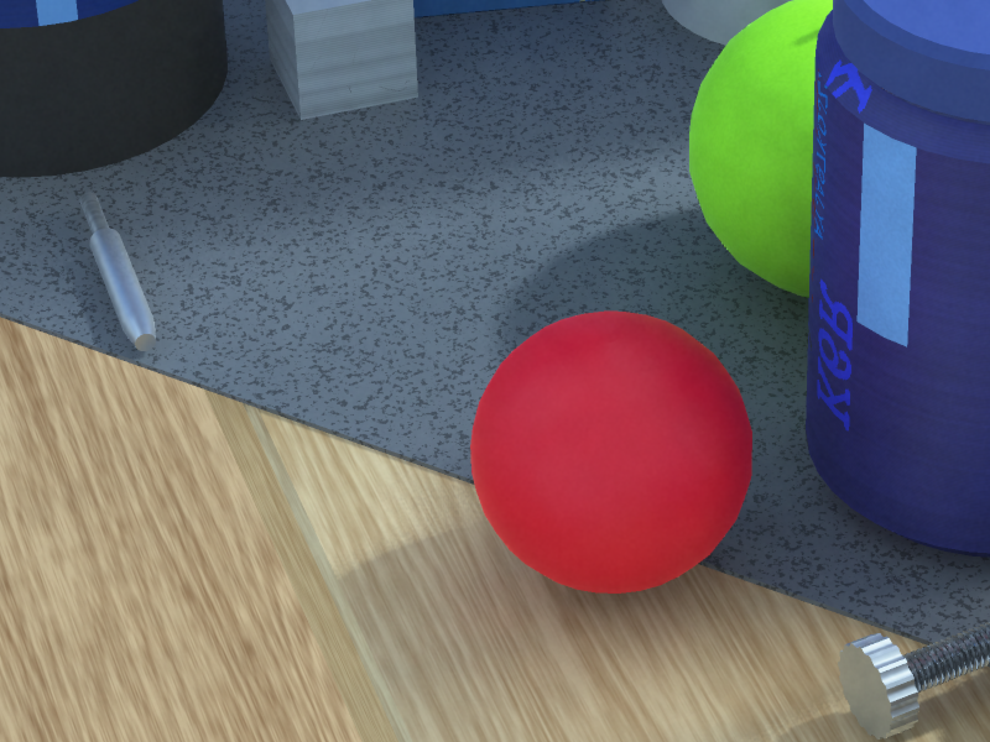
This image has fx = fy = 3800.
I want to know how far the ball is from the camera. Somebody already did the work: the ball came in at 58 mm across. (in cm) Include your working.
Physical size ≈ 5.8 cm (as stated)
Edges: (470, 452), (751, 452)
Apparent size = 751 − 470 = 281 px
Depth = focal length × physical size ÷ apparent size = 3800 × 5.8 ÷ 281 = 78.4 cm
